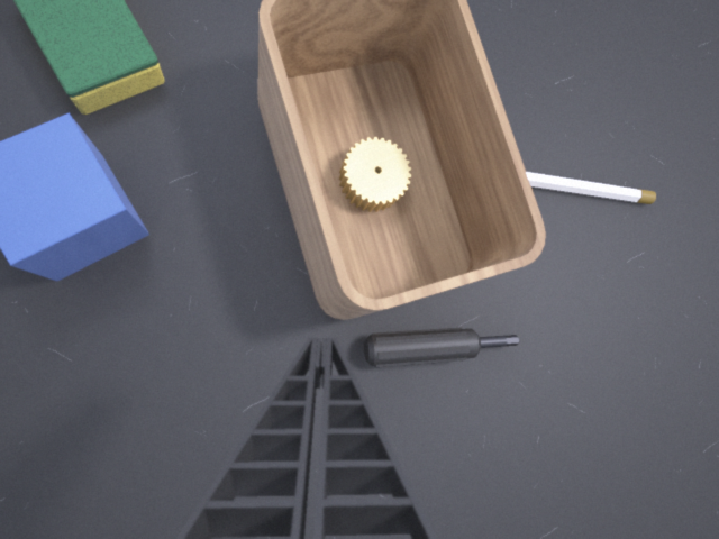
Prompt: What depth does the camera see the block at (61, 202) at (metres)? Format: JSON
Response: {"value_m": 0.248}

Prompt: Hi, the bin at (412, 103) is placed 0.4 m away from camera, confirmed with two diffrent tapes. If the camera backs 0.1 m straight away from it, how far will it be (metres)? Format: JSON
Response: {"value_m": 0.5}

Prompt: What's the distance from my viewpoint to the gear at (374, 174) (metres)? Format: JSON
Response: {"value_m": 0.358}

